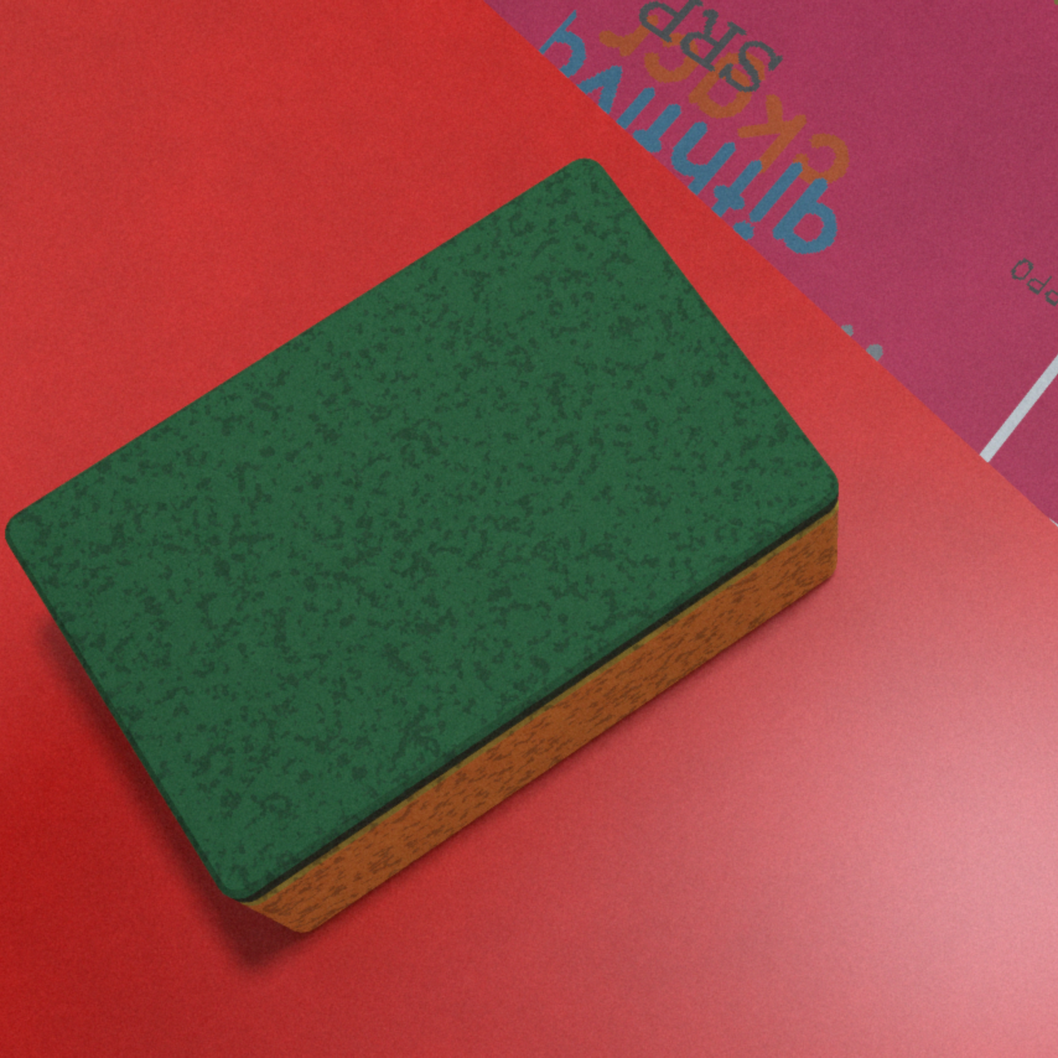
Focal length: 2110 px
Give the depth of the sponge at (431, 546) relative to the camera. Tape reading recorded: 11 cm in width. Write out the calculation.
Actual size = 11.0 cm (given)
Endpoints: (130, 742), (744, 354)
Size in the image = √((744 − 130)² + (742 − 354)²) = 726 px
Depth = focal length × actual size ÷ size in the image = 2110 × 11.0 ÷ 726 = 32.0 cm
